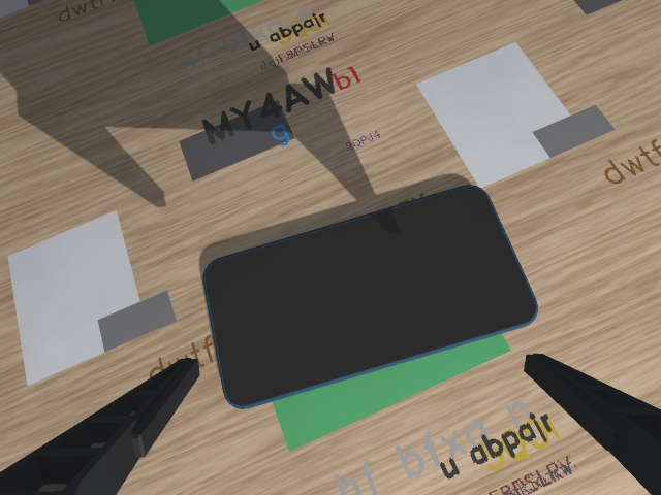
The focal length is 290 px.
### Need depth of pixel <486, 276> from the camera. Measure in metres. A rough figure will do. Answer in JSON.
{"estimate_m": 0.14}

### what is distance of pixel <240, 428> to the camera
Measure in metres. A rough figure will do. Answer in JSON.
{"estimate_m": 0.14}

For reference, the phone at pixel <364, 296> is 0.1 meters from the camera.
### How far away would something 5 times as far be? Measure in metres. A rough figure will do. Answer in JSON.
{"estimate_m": 0.5}

